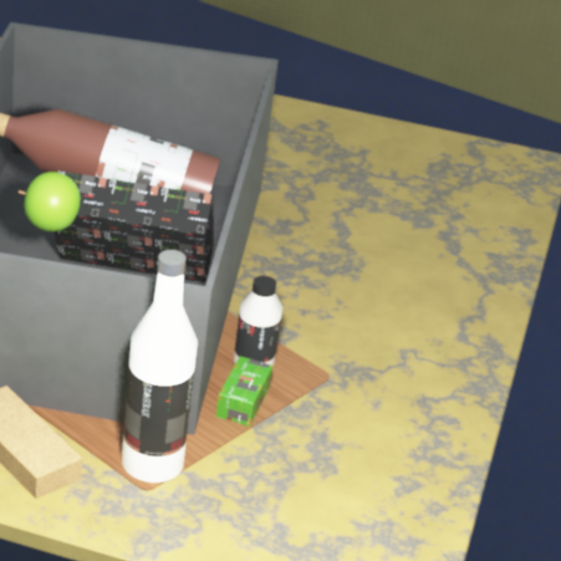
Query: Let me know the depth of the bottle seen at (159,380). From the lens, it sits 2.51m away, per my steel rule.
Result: 2.51m
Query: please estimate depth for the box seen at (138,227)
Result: 2.91m
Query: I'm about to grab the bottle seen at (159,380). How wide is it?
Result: 0.1m
